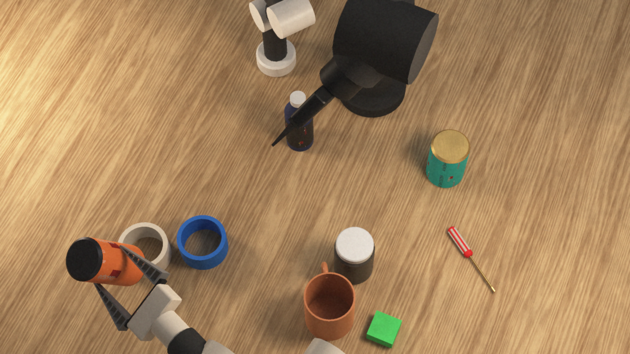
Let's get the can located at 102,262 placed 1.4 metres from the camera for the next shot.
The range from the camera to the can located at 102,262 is 1.37 metres.
